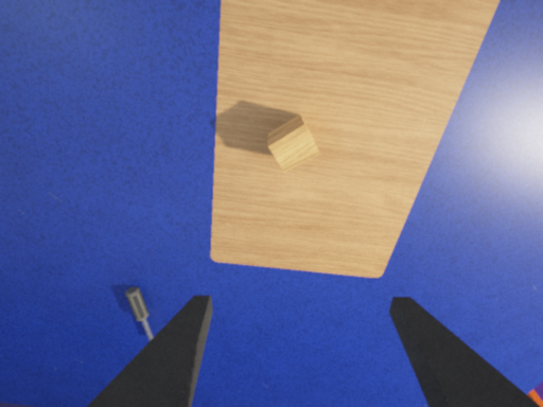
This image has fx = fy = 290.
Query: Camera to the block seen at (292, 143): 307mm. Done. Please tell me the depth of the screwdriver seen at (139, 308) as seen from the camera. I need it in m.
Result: 0.471 meters
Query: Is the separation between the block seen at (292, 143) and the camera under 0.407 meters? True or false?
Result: true
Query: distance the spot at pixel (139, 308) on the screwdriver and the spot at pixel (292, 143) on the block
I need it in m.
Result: 0.374 meters
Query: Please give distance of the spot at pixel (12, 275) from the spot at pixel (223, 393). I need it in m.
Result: 0.466 meters
